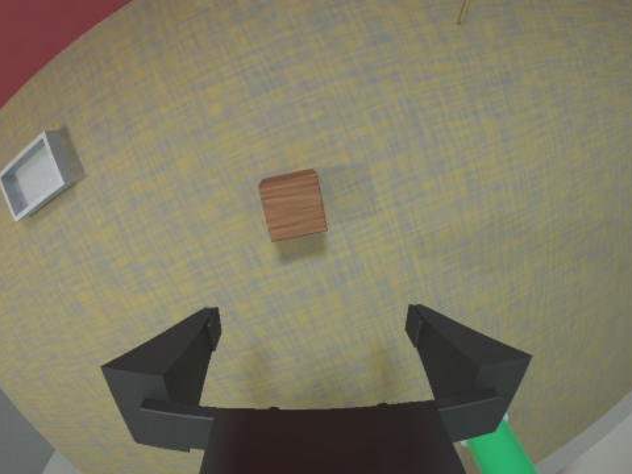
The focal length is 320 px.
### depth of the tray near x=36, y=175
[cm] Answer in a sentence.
It's roughly 24.1 cm from the lens.

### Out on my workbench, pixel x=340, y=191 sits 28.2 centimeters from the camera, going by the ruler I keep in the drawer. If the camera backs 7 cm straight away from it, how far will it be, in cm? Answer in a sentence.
It works out to 35.2 cm.

